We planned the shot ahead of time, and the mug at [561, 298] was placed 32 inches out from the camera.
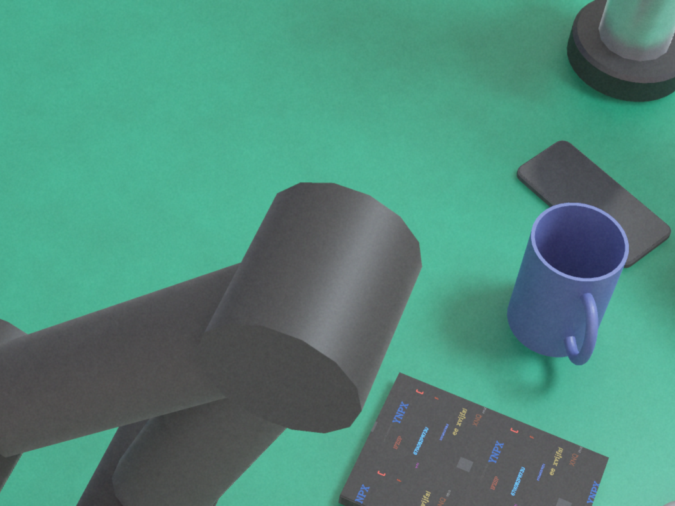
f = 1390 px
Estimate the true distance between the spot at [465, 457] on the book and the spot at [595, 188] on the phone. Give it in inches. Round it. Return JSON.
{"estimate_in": 9}
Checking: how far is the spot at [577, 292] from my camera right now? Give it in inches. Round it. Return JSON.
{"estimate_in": 32}
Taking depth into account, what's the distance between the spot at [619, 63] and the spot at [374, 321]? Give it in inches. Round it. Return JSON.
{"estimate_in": 22}
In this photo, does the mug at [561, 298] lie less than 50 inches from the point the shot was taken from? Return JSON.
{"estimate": true}
